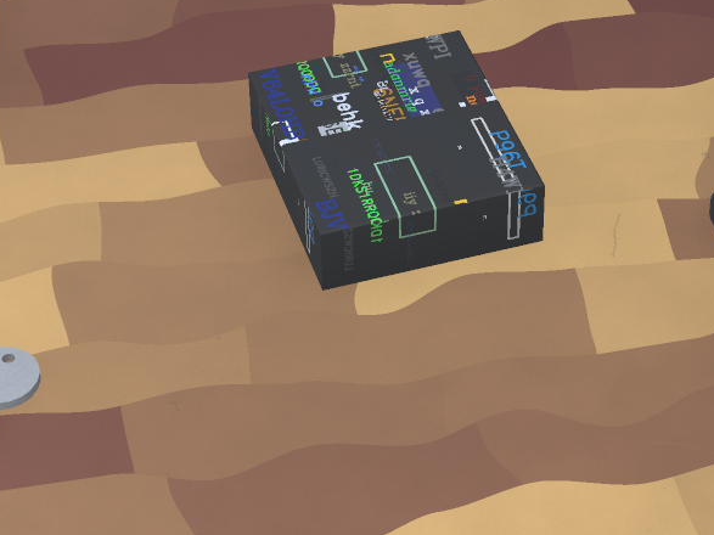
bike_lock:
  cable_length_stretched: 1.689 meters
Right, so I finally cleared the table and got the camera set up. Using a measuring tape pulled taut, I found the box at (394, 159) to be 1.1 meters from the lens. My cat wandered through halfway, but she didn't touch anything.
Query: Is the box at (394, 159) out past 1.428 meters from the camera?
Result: no
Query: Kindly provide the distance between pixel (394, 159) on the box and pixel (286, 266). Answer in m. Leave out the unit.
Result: 0.066
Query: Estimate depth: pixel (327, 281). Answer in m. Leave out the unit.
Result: 1.087
